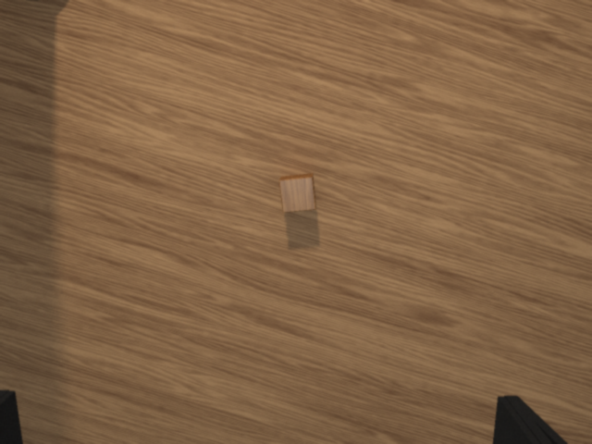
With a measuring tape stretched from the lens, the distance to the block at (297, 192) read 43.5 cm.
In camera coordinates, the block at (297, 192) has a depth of 43.5 cm.
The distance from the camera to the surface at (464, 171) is 45.6 cm.
